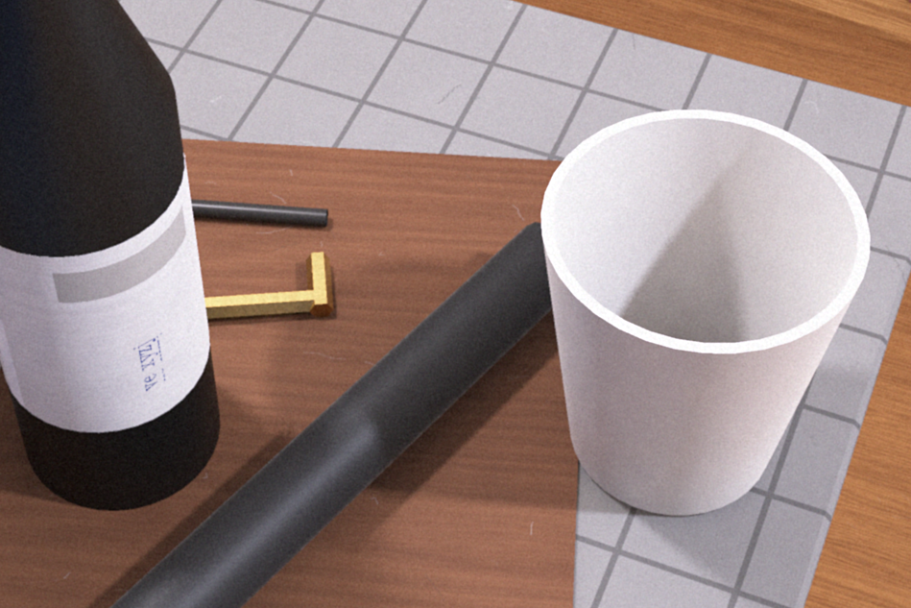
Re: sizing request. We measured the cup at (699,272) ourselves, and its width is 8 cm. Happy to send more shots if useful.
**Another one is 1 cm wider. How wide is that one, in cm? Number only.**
9

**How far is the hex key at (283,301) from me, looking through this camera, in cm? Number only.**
60

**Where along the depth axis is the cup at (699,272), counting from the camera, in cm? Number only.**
56

